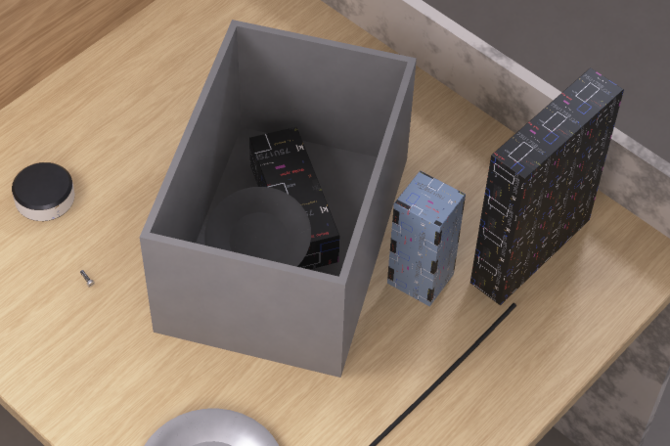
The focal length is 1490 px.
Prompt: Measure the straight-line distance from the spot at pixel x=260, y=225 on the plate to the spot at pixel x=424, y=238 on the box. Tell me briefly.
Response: It comes to 0.24 m.

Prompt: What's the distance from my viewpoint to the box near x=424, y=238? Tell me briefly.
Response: 1.92 m.

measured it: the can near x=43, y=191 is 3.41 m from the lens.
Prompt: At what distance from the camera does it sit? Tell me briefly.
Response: 3.41 m.

